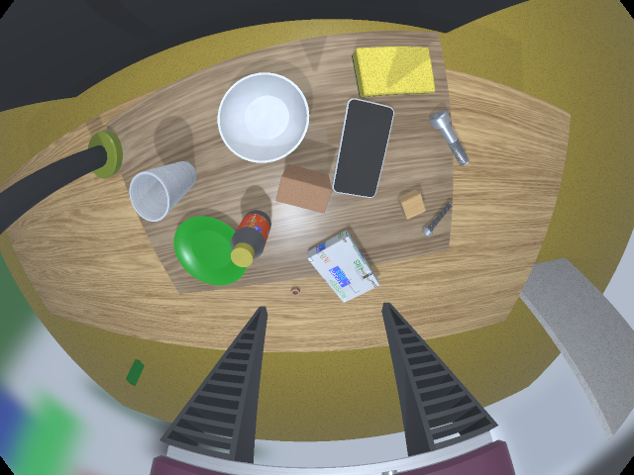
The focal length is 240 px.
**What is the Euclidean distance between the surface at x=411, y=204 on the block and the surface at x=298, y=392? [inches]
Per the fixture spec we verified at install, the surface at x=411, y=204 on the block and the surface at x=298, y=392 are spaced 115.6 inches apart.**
115.6 inches

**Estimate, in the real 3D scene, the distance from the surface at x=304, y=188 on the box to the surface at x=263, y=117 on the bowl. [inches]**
6.6 inches

